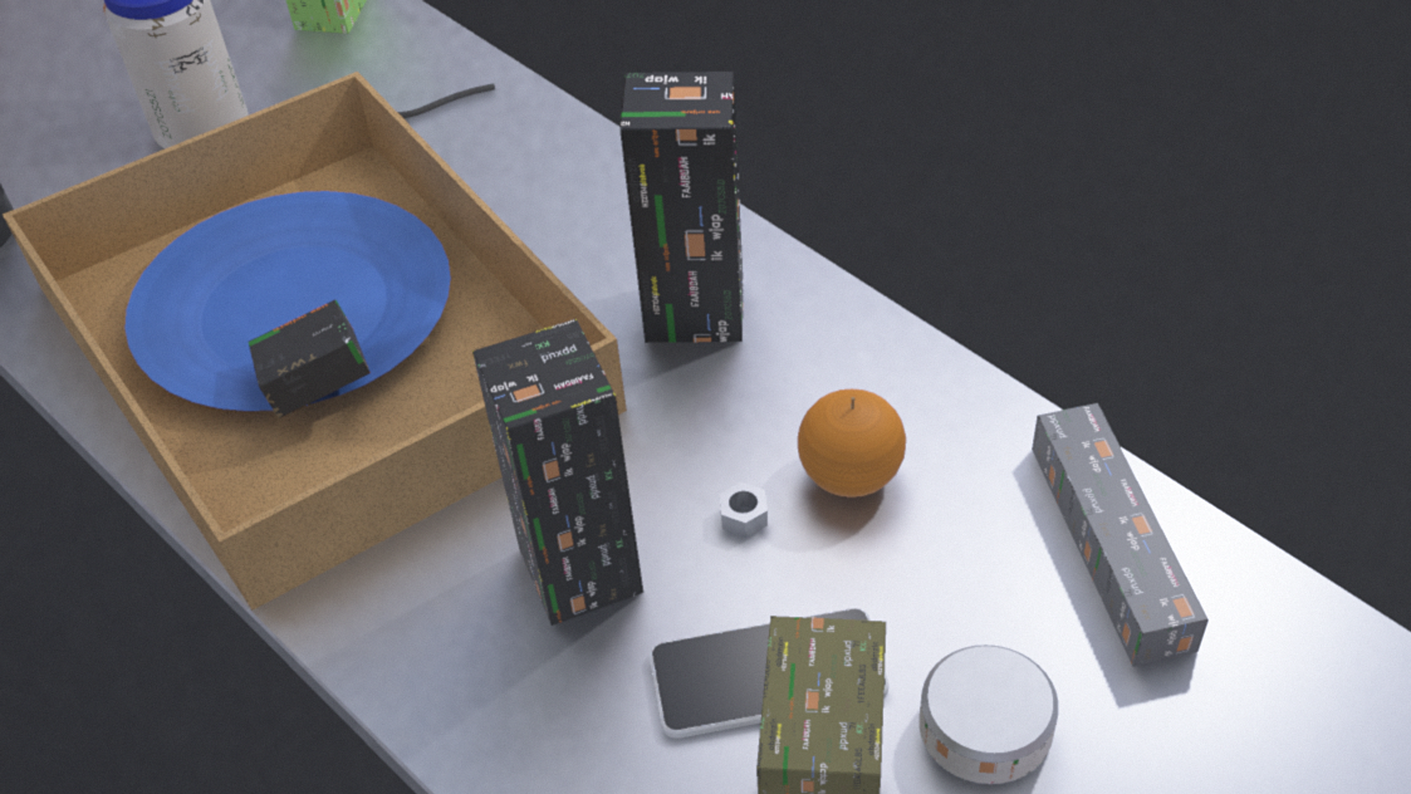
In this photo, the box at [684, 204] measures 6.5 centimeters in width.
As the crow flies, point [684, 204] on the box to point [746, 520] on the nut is 19.2 centimeters.
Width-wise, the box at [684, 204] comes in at 6.5 centimeters.
